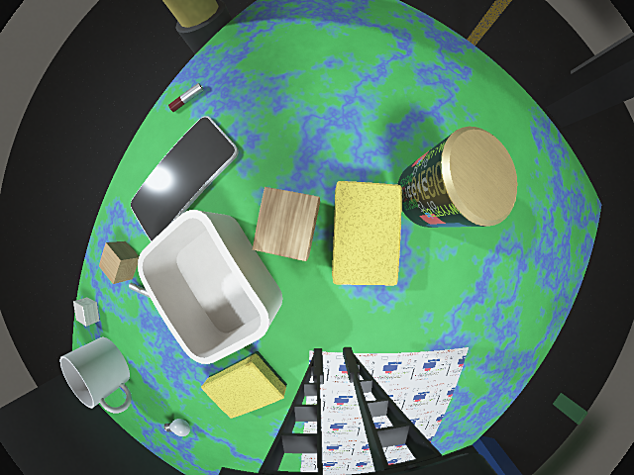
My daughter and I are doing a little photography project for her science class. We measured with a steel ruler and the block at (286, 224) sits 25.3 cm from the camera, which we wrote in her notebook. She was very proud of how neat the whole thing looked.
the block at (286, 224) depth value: 25.3 cm
